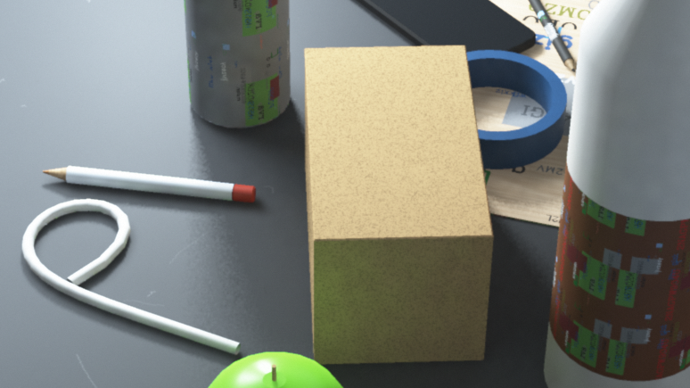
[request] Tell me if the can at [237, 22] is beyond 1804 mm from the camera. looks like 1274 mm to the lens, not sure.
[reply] No.
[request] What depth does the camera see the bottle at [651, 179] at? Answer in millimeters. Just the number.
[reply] 970
